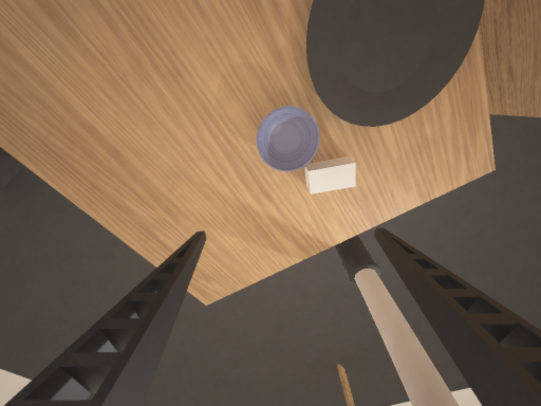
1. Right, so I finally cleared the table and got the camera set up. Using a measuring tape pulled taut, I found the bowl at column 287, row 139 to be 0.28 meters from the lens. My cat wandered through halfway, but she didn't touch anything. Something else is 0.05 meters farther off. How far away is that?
0.33 meters
